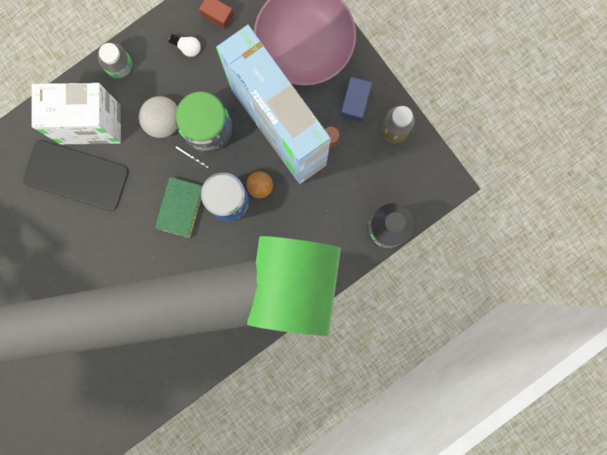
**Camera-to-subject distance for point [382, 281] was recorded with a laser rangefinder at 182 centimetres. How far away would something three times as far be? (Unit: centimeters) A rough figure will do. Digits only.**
546

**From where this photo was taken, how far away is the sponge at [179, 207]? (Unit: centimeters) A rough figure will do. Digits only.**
130

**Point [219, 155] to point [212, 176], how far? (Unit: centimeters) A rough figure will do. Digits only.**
11

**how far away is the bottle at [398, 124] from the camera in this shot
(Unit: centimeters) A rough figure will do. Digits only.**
122

